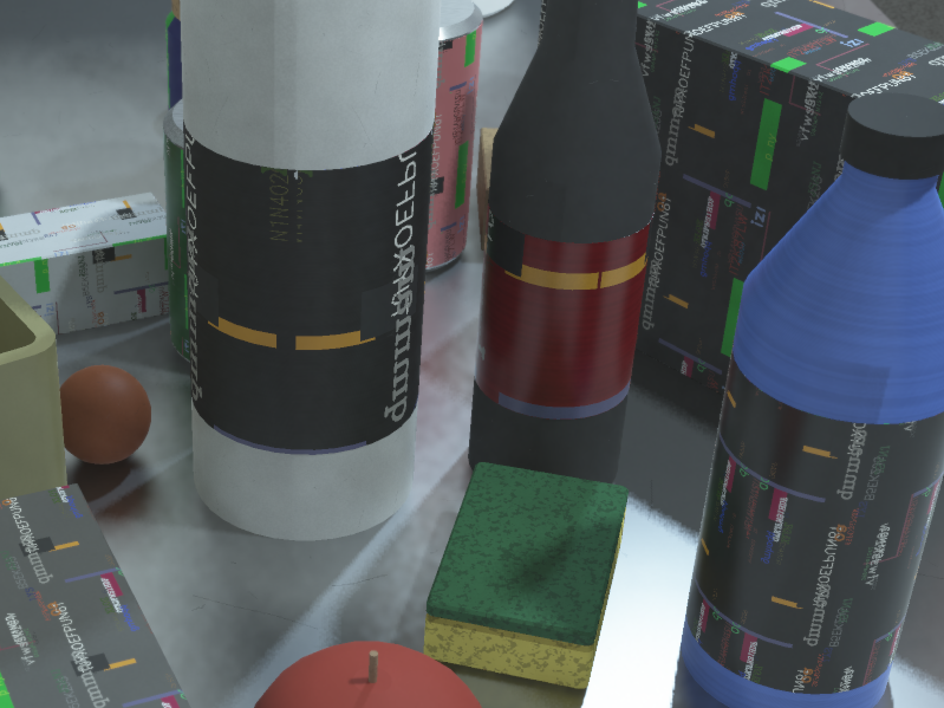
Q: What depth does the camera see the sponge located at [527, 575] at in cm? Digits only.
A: 61.5
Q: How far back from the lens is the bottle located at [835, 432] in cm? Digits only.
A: 52.4
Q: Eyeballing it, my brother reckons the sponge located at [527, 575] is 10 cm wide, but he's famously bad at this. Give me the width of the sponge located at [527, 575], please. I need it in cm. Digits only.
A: 5.8
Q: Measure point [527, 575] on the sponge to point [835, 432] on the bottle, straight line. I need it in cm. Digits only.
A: 12.8
